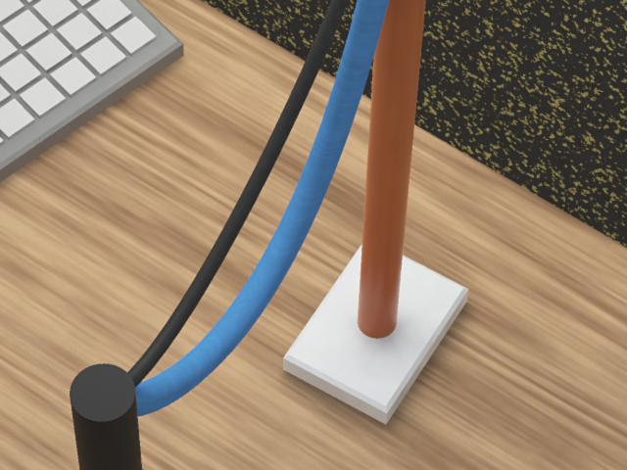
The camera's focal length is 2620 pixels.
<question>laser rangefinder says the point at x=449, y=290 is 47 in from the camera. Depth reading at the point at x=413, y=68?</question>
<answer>39 in</answer>
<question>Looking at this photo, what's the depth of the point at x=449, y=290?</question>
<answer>47 in</answer>
